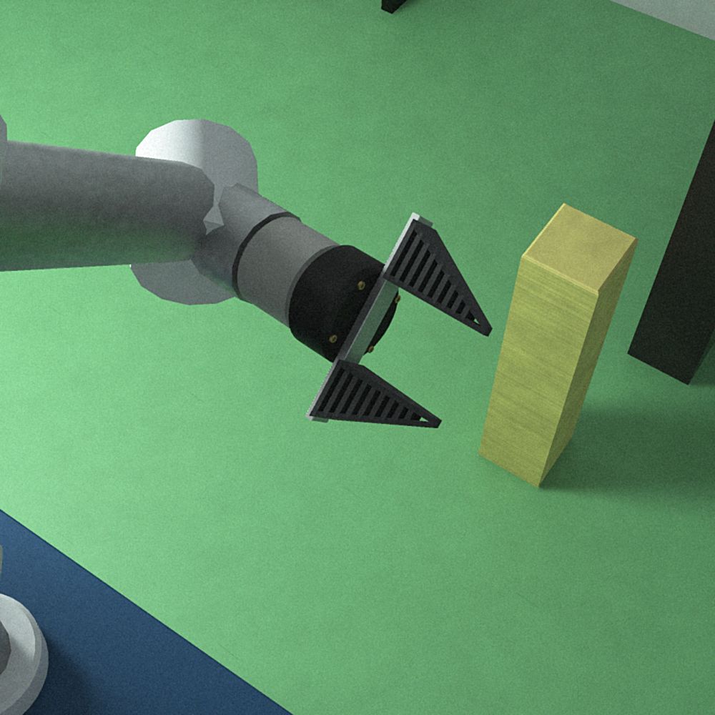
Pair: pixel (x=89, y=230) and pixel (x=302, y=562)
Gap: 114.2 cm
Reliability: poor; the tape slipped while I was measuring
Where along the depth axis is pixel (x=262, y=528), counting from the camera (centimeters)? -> approximately 180.5 cm
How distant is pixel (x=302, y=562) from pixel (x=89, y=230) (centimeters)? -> approximately 127.9 cm
